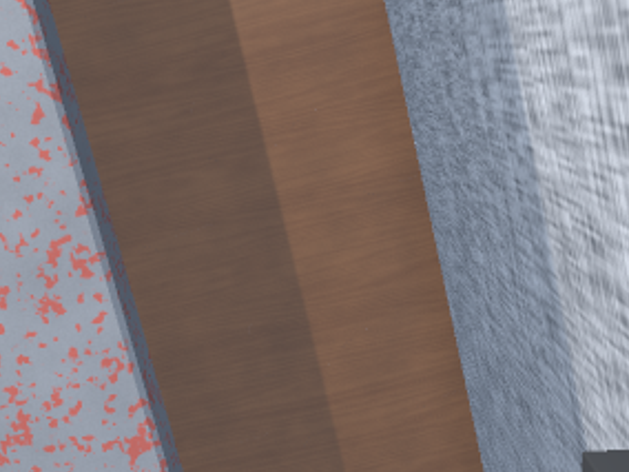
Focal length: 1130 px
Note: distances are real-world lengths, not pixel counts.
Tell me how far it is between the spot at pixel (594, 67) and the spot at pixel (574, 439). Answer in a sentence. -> As the crow flies, the spot at pixel (594, 67) to the spot at pixel (574, 439) is 9.3 in.
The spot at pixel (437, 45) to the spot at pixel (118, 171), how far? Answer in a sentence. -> The straight-line distance between the spot at pixel (437, 45) and the spot at pixel (118, 171) is 14.9 in.
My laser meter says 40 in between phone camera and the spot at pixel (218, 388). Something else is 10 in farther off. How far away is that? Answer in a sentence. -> That comes to 50 in.
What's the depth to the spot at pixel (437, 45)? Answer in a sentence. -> The range from the camera to the spot at pixel (437, 45) is 27.7 in.
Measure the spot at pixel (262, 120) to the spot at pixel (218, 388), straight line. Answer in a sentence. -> The spot at pixel (262, 120) and the spot at pixel (218, 388) are 9.6 in apart.
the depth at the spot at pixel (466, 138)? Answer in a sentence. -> The spot at pixel (466, 138) is at a depth of 26.4 in.
